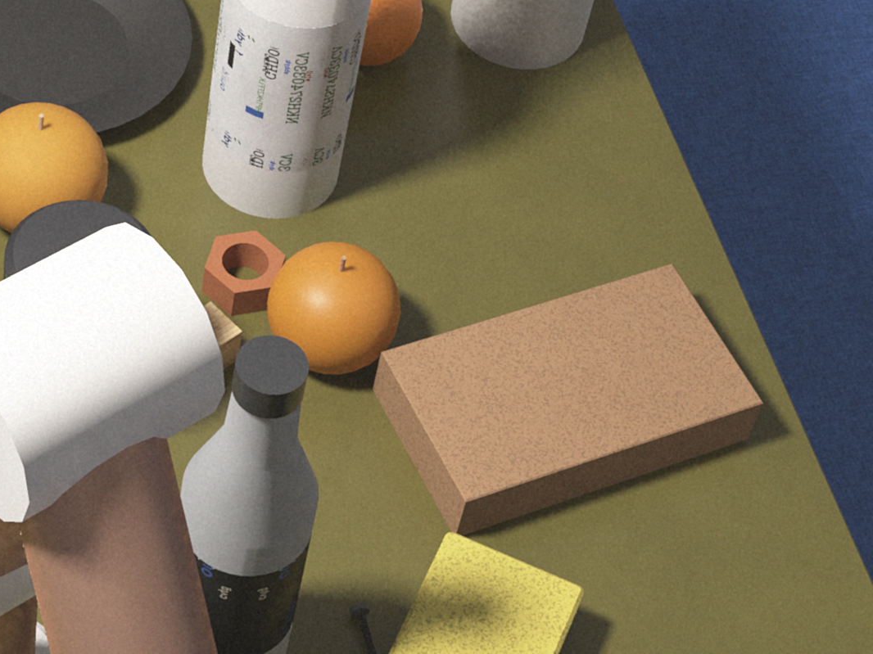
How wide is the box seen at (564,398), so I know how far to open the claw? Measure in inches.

Close to 4.1 inches.

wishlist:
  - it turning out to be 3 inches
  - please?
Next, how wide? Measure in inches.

About 4.1 inches.

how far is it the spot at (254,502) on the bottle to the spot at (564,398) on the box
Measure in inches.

It's about 10.3 inches.

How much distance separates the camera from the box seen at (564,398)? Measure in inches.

Around 49.6 inches.

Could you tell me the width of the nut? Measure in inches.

It's about 1.4 inches across.

